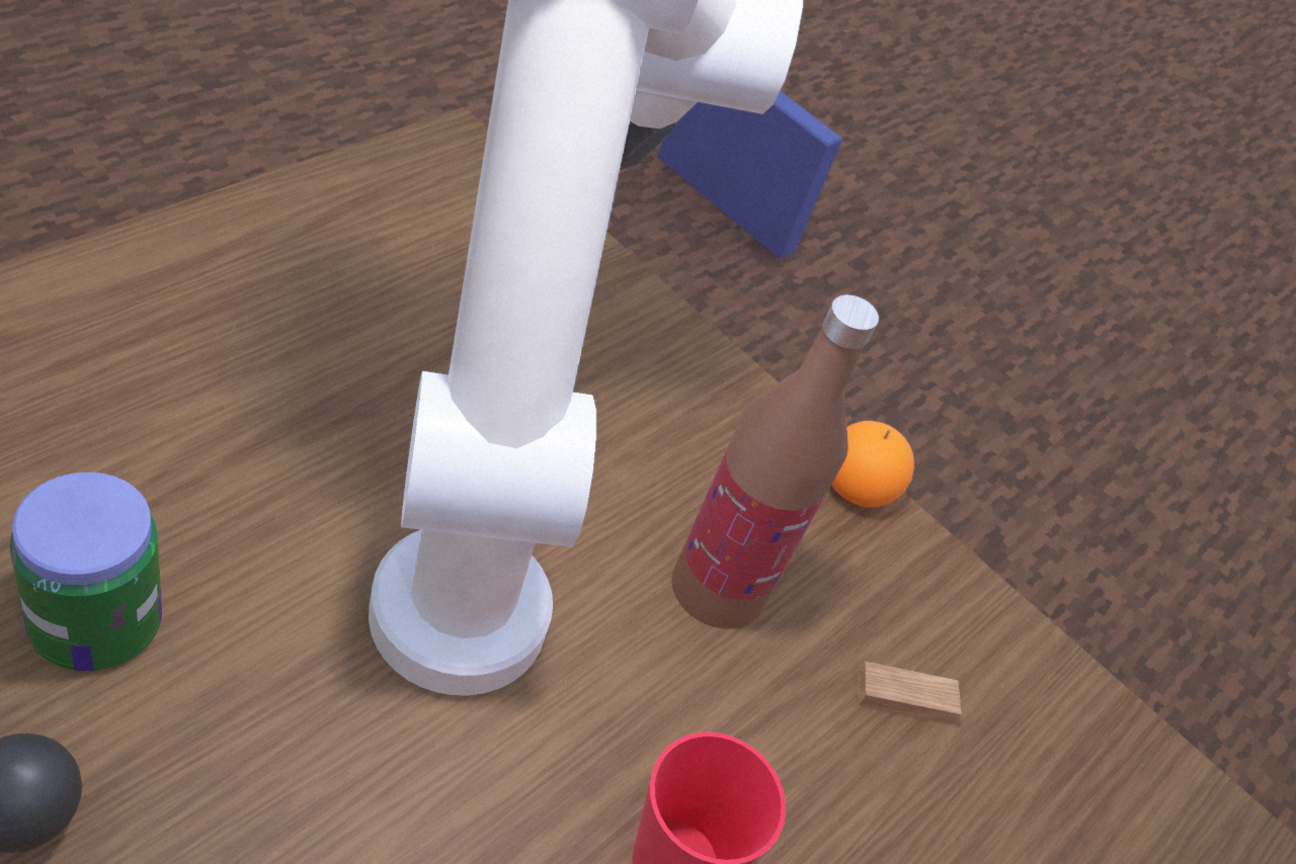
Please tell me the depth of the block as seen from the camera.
968 millimetres.
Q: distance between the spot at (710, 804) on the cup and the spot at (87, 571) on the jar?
Just about 414 millimetres.
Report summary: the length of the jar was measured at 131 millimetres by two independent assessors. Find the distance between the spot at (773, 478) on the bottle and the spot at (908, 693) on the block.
229 millimetres
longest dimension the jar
131 millimetres, as you mentioned.
